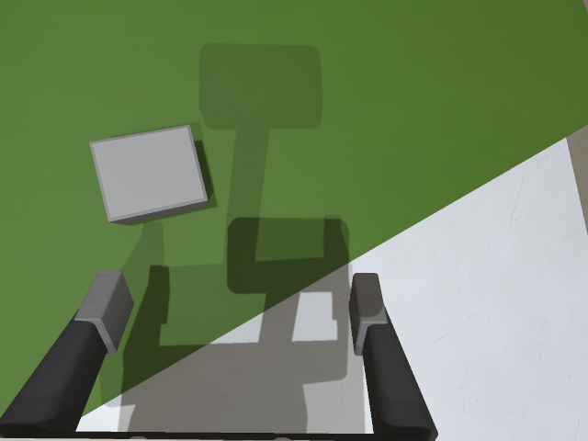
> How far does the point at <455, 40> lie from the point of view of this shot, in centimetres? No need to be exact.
26 cm
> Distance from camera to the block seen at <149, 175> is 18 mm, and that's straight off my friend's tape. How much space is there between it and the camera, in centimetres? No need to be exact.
18 mm can't be right. It looks like about 18 cm.
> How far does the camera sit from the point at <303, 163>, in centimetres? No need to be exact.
23 cm
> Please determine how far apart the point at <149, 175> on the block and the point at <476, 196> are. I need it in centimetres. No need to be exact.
20 cm
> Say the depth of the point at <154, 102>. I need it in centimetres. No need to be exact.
22 cm
